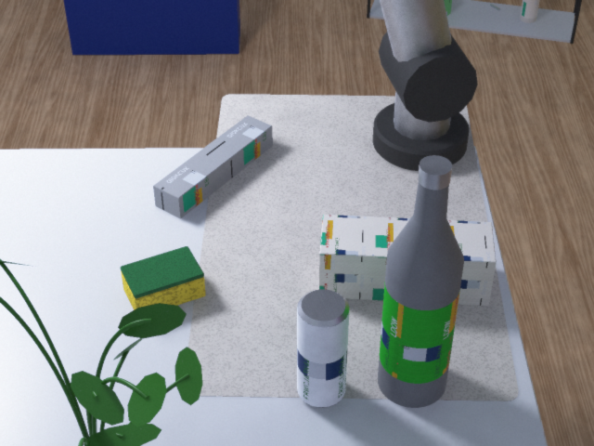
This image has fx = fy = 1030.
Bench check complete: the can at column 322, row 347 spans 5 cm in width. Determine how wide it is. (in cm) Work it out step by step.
Actual size ~ 5.0 cm, as given
So the width is 5.0 cm.
